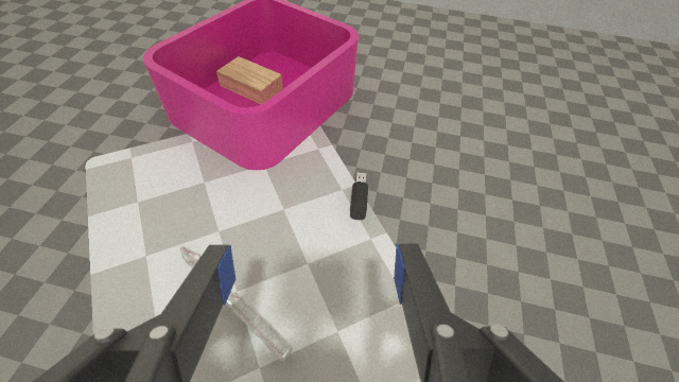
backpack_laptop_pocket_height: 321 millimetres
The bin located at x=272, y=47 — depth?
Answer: ~423 millimetres
